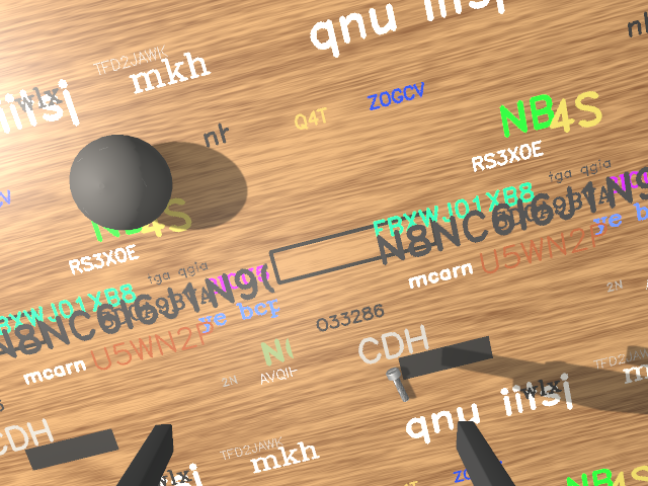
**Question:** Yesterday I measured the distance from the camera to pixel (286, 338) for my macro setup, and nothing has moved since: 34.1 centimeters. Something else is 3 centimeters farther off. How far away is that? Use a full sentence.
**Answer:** That would be 37.1 centimeters.

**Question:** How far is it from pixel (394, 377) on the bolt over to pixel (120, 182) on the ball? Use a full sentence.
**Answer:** The distance from pixel (394, 377) on the bolt to pixel (120, 182) on the ball is 22 centimeters.

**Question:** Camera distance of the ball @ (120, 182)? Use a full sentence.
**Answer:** Relative to the camera, the ball @ (120, 182) sits at a depth of 26.4 centimeters.

